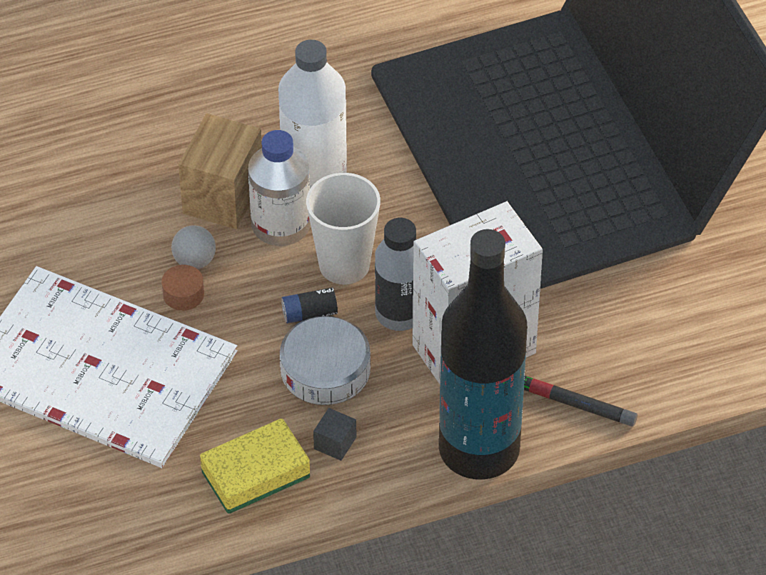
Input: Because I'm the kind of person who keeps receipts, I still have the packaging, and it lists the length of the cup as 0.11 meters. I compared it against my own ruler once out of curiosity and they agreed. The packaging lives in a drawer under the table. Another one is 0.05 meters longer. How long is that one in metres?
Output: 0.16
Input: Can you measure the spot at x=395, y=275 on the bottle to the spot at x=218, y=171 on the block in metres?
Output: 0.22
